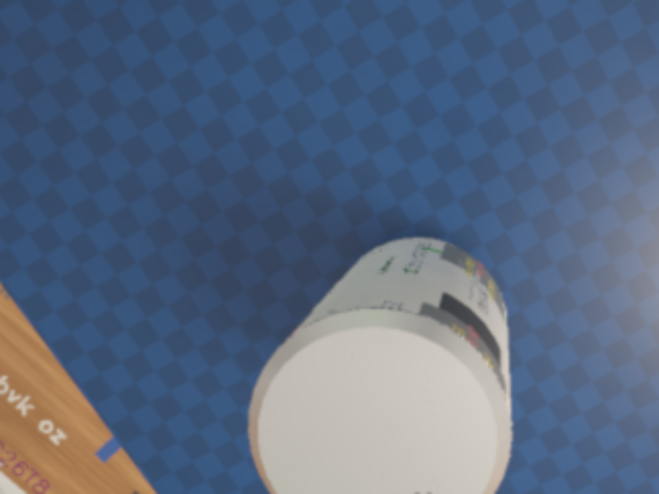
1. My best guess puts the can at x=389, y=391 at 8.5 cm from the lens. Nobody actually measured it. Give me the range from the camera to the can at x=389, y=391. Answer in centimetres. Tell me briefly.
It's roughly 18.6 cm from the lens.
